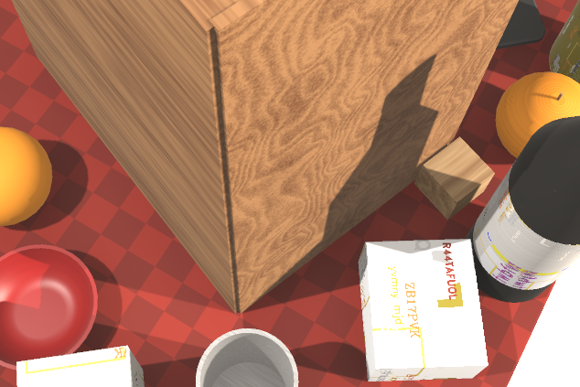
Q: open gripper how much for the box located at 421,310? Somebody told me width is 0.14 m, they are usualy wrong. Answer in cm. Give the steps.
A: Depth ~ 67.5 cm
Edge pixels: (362, 314), (480, 305)
Apparent size = sqrt((480 - 362)**2 + (314 - 305)**2) = 118 px
Focal length ~ 890 px
Real size = depth * apparent size / focal length = 67.5 * 118 / 890 = 8.9 cm
